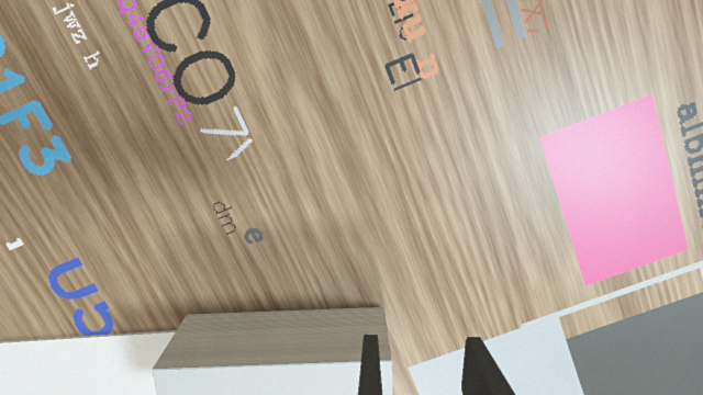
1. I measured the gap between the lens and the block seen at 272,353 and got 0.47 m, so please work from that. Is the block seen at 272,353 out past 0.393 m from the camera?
yep
